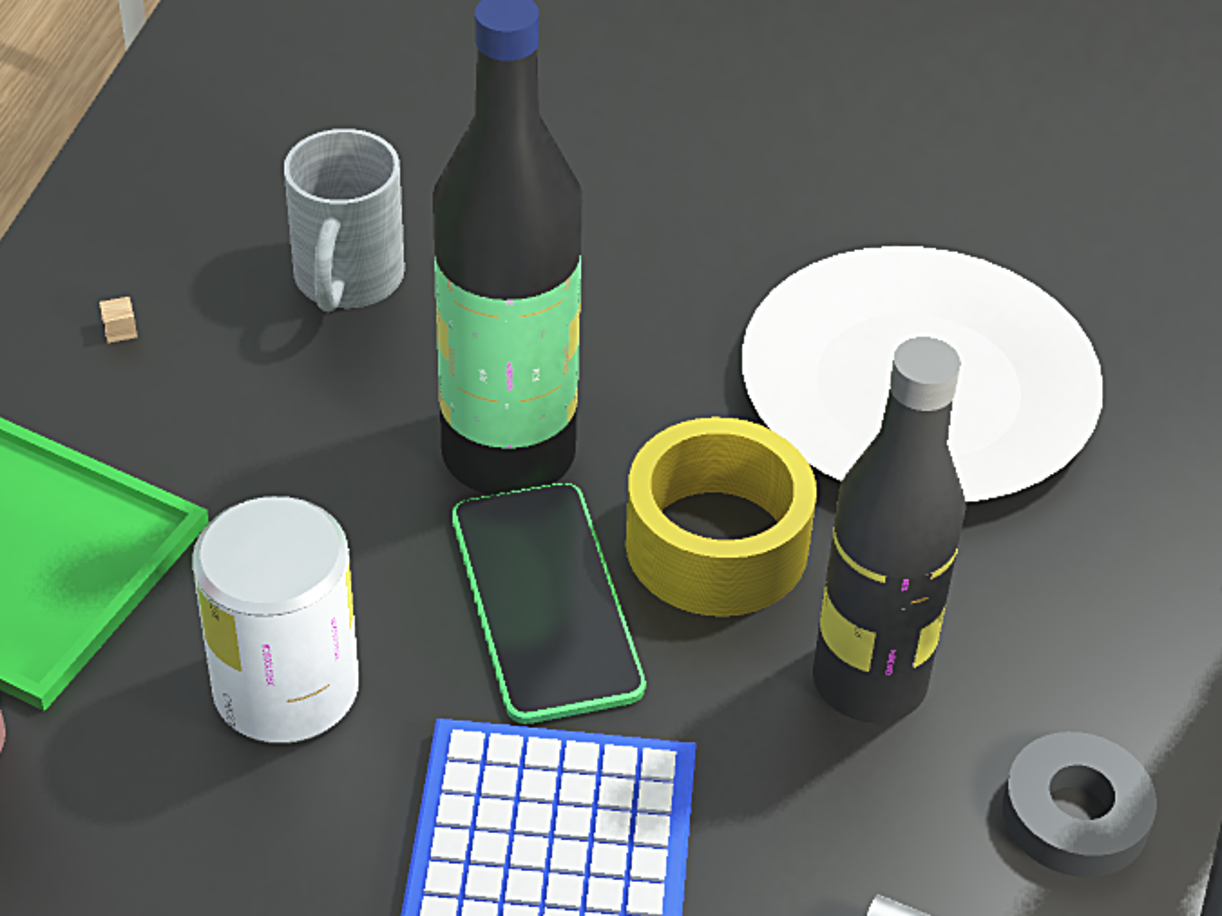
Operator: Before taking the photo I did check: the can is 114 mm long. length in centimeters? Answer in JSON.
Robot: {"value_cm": 11.4}
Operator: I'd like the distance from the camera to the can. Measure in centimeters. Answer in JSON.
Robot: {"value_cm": 98.1}
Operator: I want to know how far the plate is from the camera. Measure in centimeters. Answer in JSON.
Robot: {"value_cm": 125.5}
